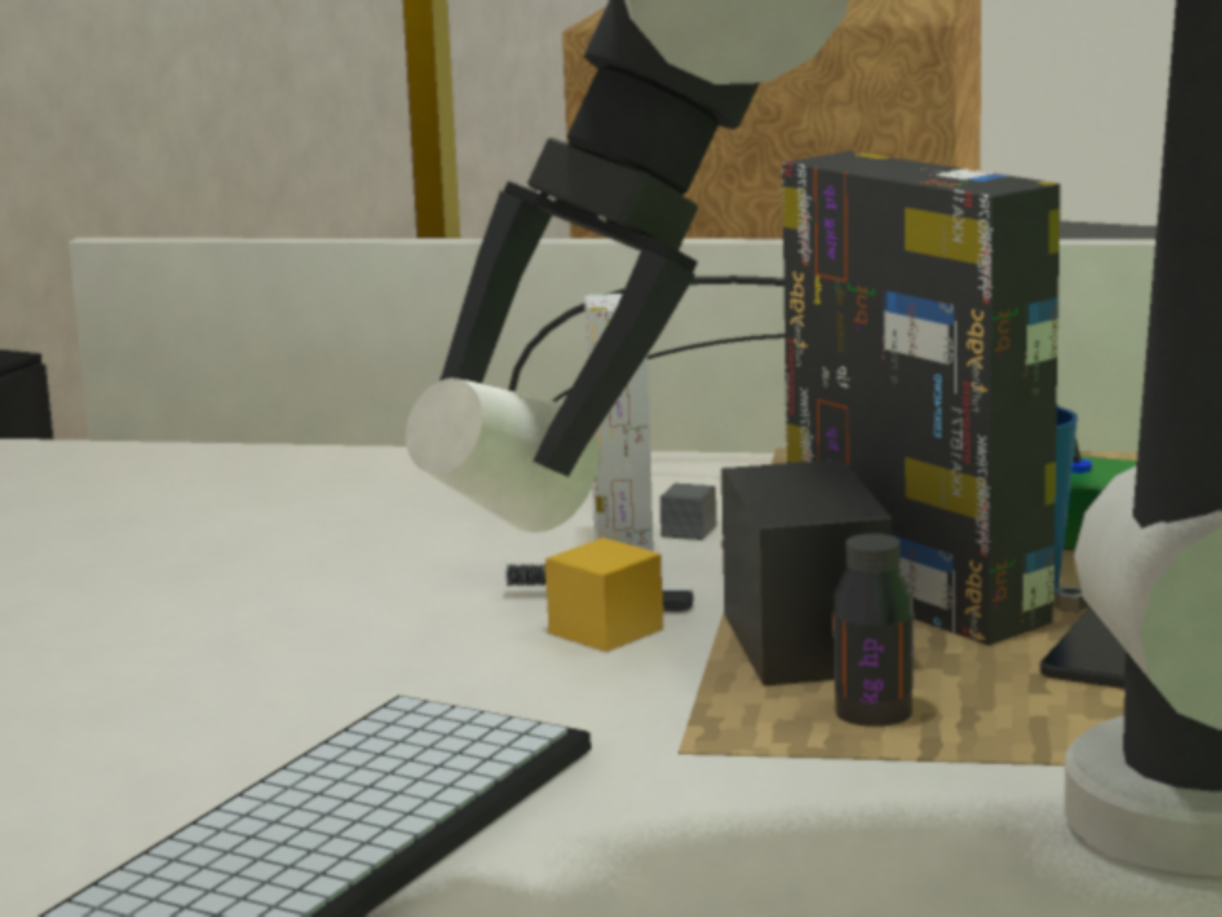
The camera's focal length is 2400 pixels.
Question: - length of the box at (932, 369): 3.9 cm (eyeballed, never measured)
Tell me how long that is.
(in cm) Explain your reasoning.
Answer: Distance from the camera ≈ 150.1 cm
Edges: (913, 618), (921, 164)
Size in pixels = √((921 − 913)² + (618 − 164)²) = 454 px
Physical size = distance from the camera × size in pixels ÷ focal length = 150.1 × 454 ÷ 2400 = 28.4 cm
